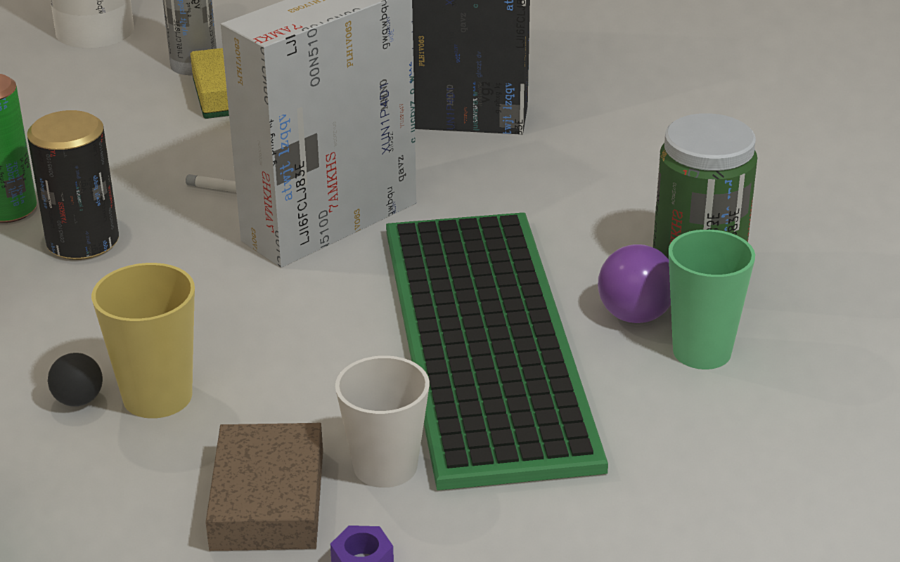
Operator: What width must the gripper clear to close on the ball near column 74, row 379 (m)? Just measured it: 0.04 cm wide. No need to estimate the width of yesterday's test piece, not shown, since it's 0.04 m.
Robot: Roughly 0.04 m. The 0.04 cm figure must have the wrong number or unit.
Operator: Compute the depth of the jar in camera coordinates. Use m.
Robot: 1.36 m.
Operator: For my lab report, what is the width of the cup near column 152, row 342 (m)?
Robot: 0.07 m.
